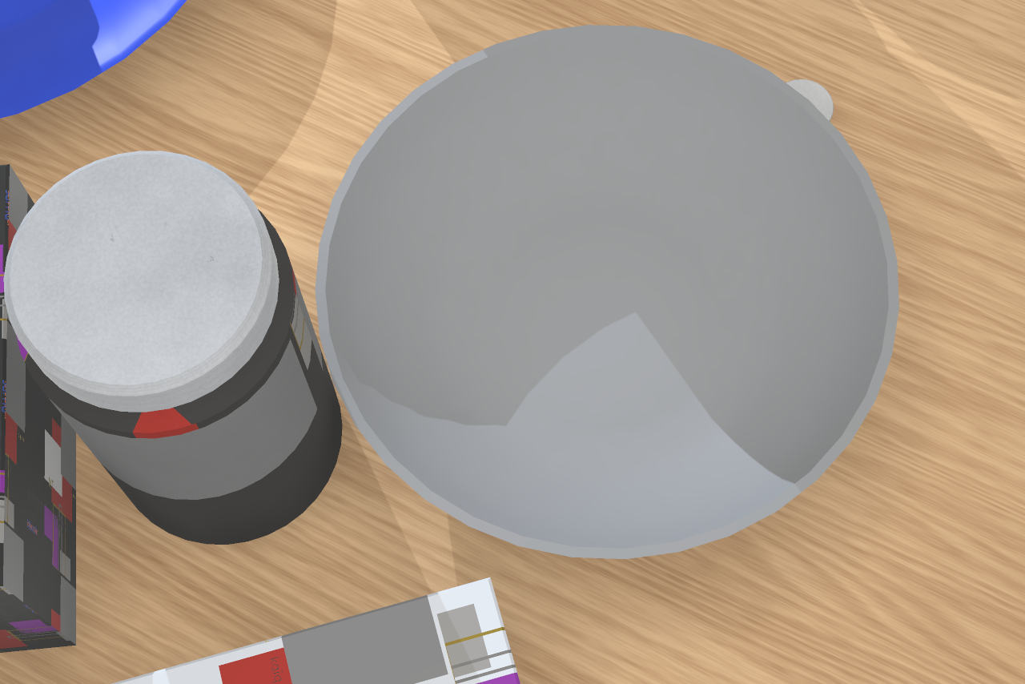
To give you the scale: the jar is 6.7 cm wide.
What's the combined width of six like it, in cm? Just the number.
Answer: 40.2
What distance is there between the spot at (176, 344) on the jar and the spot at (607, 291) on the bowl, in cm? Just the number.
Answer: 17.3
